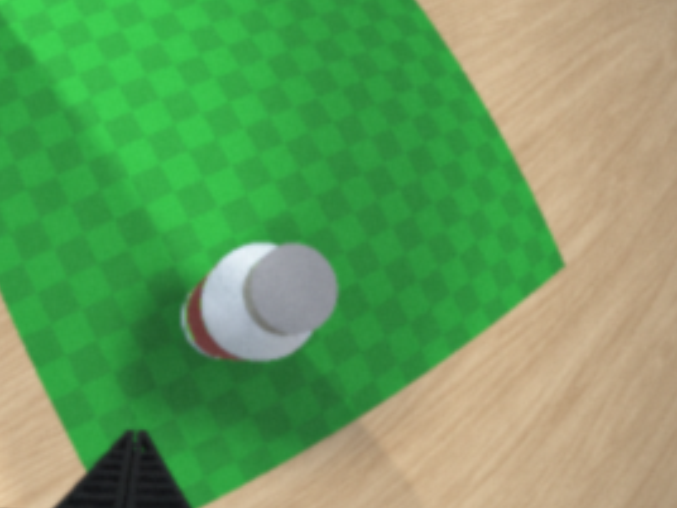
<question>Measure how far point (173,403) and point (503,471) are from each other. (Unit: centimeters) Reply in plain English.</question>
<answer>23.8 centimeters or so.</answer>
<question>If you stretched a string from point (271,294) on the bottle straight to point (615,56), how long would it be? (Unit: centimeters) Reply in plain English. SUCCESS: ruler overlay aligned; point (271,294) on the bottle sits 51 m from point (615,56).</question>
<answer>I think there's been a mix-up: it looks like 51.4 centimeters, not 51 m.</answer>
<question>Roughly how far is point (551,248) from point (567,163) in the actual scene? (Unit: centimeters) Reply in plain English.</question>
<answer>approx 8.1 centimeters</answer>
